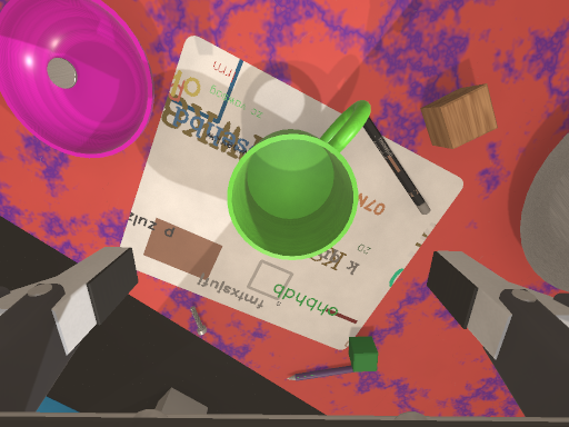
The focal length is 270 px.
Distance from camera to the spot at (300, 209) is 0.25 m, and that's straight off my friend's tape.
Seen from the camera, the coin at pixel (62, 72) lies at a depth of 0.209 m.
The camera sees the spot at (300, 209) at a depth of 0.25 m.
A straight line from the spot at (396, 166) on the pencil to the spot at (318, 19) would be 0.13 m long.
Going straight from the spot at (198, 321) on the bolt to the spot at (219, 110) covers 0.215 m.
